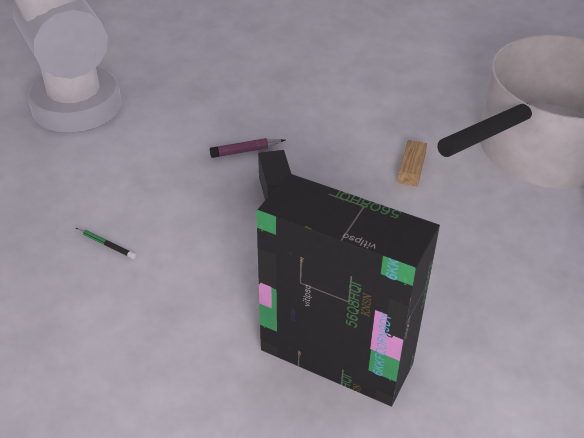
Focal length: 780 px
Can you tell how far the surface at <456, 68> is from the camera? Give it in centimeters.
around 123.8 cm
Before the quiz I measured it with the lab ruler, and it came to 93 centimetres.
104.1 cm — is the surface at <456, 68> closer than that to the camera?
yes
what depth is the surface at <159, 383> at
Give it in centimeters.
around 60.2 cm
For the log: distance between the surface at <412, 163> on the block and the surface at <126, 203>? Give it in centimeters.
around 28.4 cm
